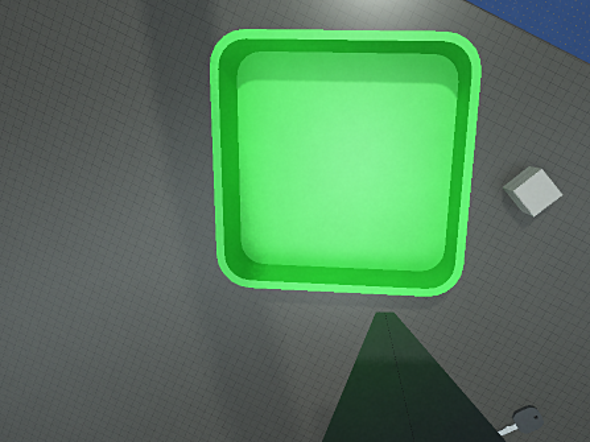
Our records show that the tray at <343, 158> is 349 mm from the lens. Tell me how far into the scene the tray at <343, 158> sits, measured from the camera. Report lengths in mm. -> 349
